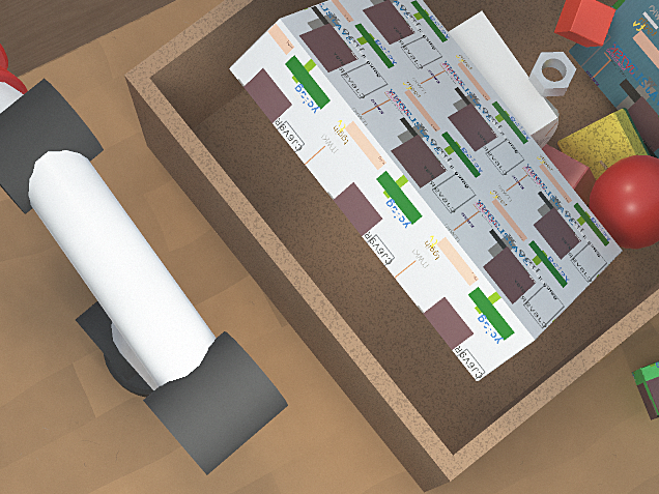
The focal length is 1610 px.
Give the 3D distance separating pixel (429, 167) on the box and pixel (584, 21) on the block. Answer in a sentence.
That's roughly 30.7cm.
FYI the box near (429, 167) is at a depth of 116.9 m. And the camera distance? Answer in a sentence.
About 116.9cm, going by the photo. Is 116.9 m a typo?
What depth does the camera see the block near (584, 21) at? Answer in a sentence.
Its depth is about 140cm.
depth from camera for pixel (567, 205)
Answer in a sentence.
Its depth is about 128.6cm.
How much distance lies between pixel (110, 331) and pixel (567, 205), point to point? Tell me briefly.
Looks like 37.5cm.
